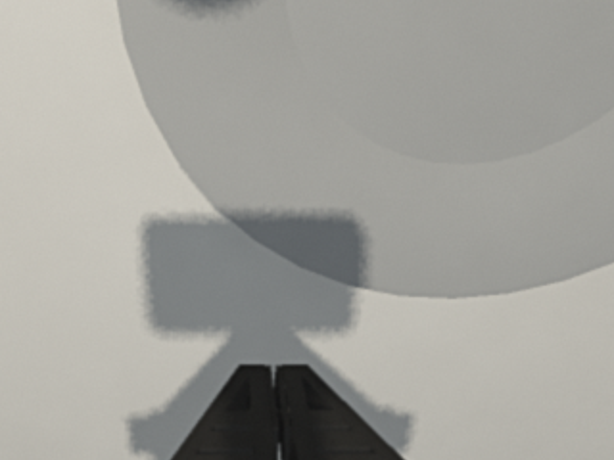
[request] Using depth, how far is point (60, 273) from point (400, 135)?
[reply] 13.3 cm
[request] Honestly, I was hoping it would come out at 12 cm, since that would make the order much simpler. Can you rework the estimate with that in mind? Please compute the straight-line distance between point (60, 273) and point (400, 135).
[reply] 13.3 cm
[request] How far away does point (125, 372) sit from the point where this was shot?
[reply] 22.4 cm
